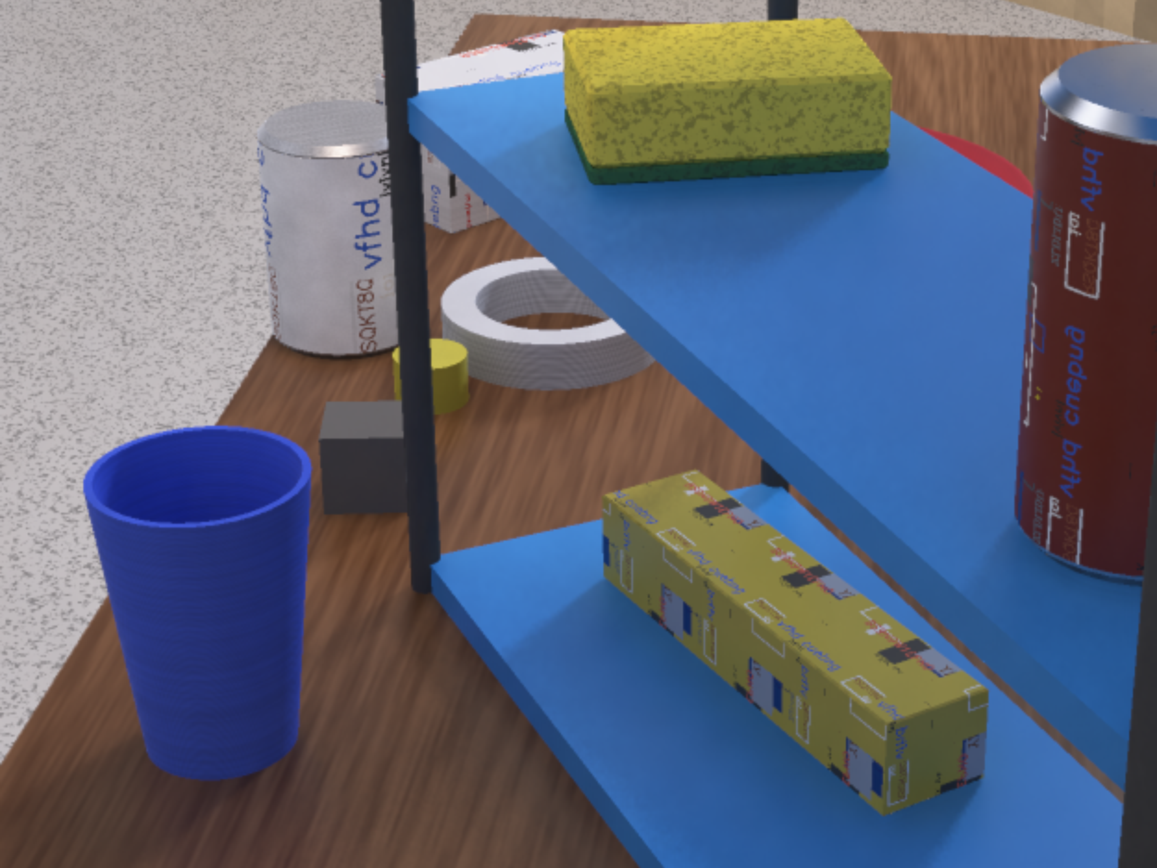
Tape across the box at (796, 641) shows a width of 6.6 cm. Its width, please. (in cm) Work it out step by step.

True size ≈ 6.6 cm, as given
Answer: 6.6 cm
